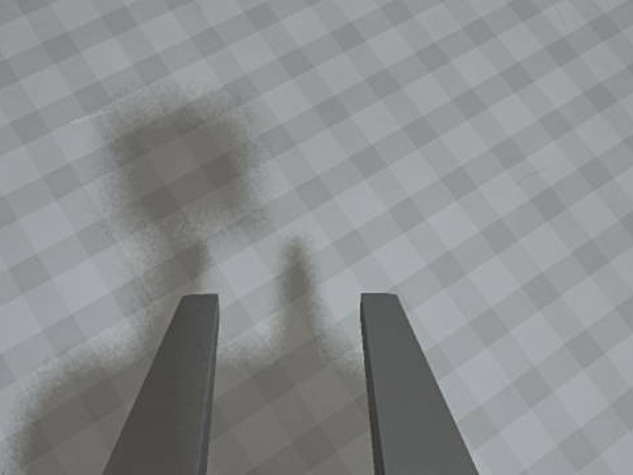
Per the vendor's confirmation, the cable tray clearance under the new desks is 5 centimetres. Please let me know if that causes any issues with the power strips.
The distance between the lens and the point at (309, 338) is 22 centimetres.
